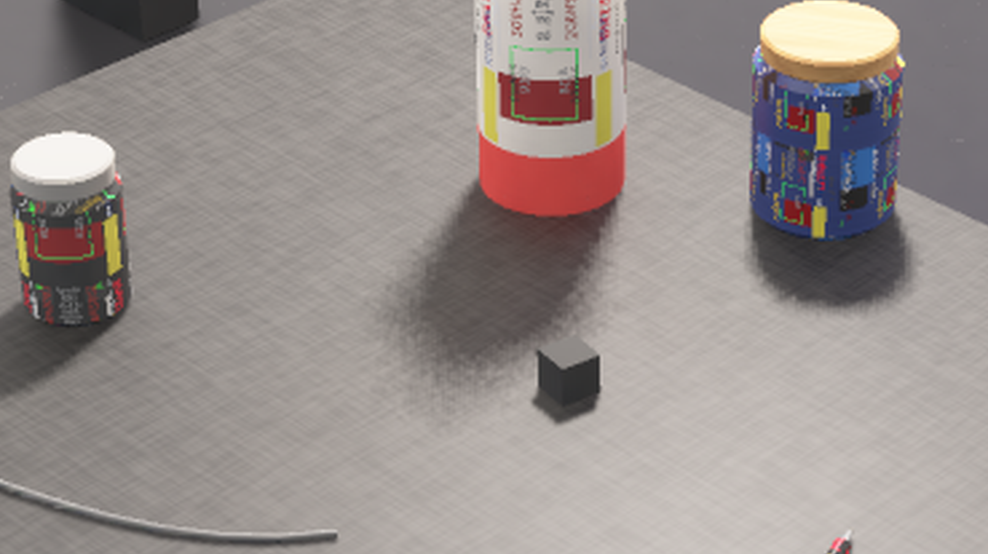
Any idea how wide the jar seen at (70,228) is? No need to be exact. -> 6 cm.
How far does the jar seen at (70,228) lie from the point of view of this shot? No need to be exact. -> 164 cm.
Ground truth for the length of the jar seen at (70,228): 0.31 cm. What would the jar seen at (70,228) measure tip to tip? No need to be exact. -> Roughly 11 cm. The 0.31 cm figure must have the wrong number or unit.
